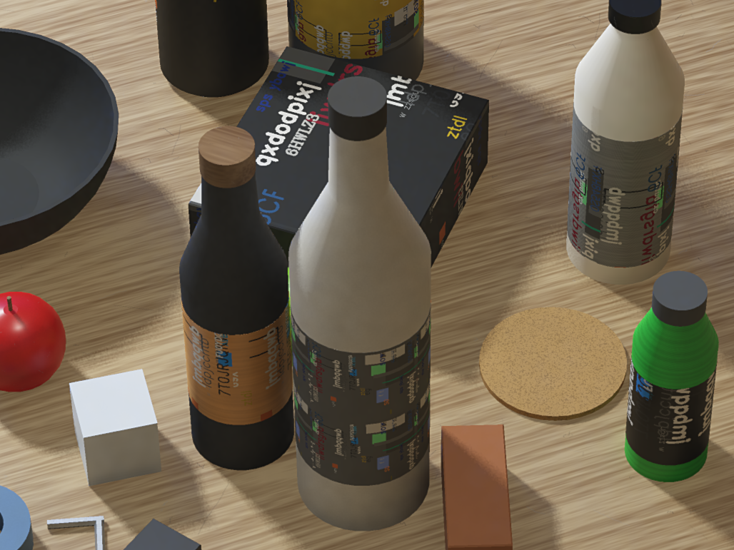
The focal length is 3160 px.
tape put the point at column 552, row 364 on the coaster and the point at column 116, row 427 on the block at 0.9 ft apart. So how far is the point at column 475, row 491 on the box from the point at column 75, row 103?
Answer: 1.4 ft
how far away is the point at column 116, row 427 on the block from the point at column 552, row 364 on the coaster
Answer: 0.9 ft
